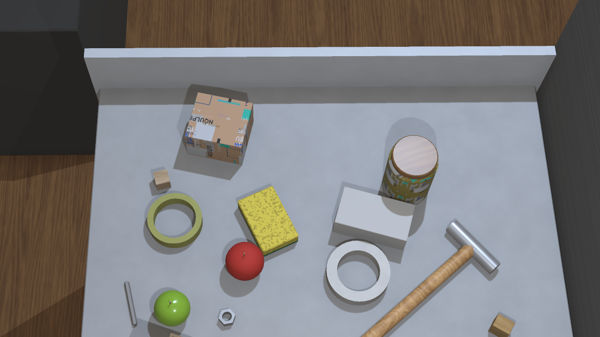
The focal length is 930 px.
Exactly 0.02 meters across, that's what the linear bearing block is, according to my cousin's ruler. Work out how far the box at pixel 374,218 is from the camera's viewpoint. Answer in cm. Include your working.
Real size: about 8.5 cm
Edge pixels: (368, 241), (380, 195)
Size in the image = sqrt((380 - 368)^2 + (241 - 195)^2) = 48 px
Distance from the camera = focal length * real size / size in the image = 930 * 8.5 / 48 = 164.7 cm
